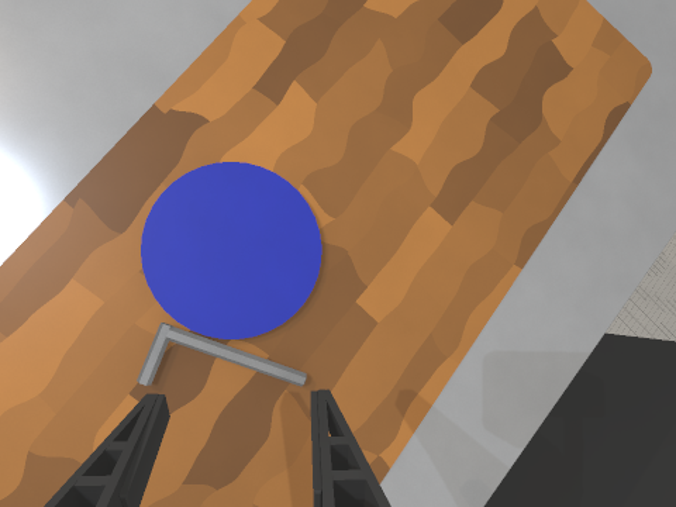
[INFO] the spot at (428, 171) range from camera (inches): 9.2
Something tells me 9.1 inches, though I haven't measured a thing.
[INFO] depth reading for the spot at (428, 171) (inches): 9.2
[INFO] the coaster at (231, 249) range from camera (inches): 7.9
